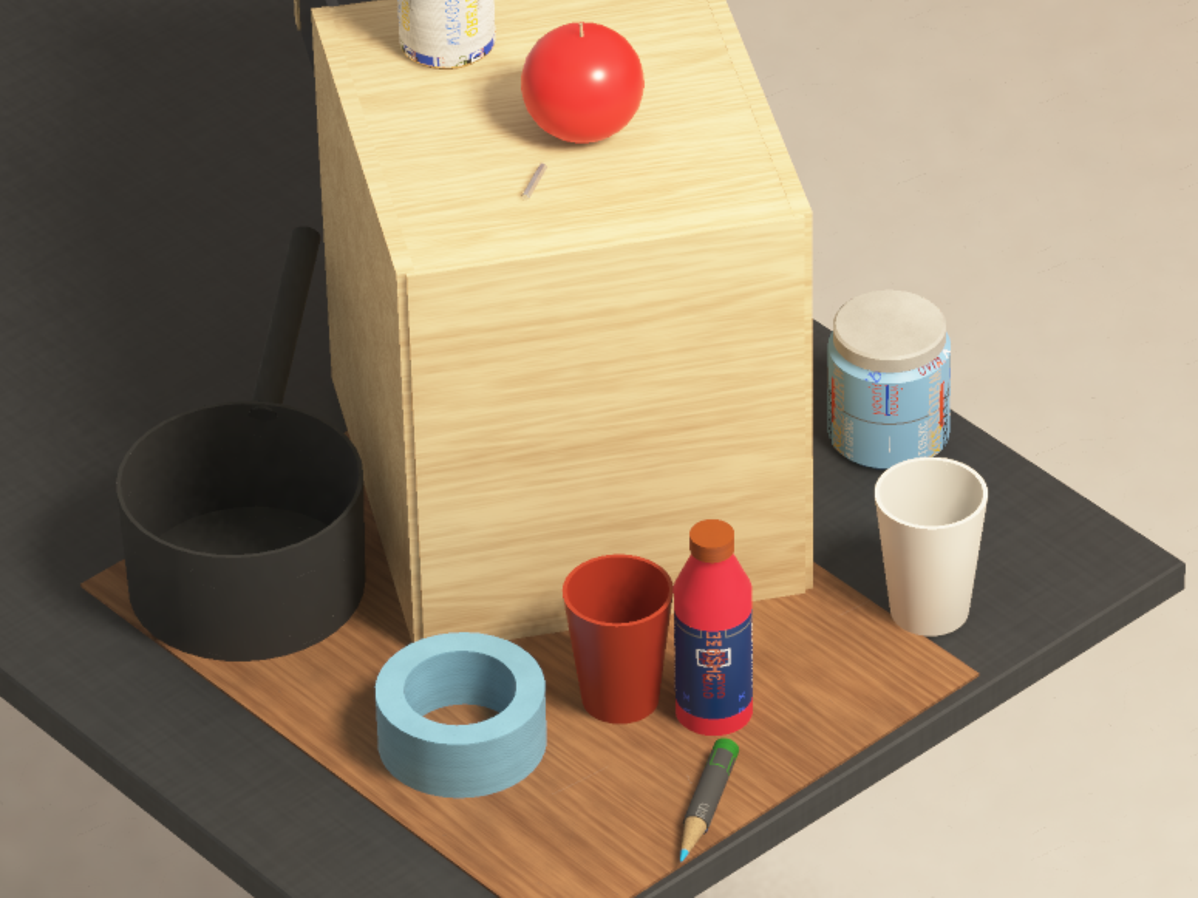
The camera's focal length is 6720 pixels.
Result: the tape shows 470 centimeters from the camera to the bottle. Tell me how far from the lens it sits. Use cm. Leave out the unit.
470
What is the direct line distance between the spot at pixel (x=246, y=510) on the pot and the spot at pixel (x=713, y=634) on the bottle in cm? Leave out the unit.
43
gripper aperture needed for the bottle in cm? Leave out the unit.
5
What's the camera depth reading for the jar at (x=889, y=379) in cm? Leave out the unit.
494
